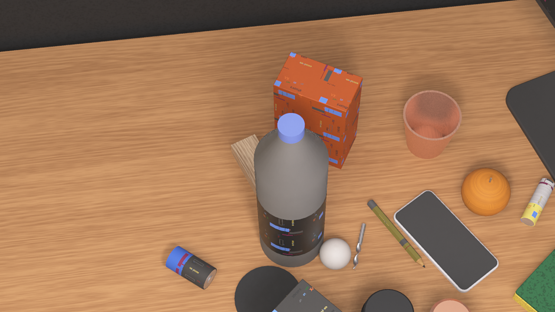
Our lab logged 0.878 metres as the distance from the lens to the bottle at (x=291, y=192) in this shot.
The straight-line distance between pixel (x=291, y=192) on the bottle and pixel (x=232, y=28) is 0.368 metres.
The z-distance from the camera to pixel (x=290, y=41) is 1.177 metres.
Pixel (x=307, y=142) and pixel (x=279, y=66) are 0.316 metres apart.
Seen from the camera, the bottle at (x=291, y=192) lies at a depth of 0.878 metres.
